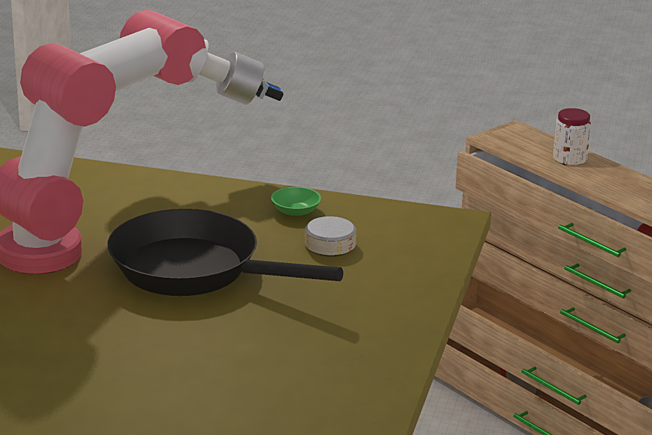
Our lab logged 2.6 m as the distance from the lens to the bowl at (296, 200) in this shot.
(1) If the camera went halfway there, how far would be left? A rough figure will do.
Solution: 1.3 m
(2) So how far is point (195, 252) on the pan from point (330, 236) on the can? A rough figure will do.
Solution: 0.2 m
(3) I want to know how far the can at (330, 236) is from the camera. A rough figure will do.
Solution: 2.4 m
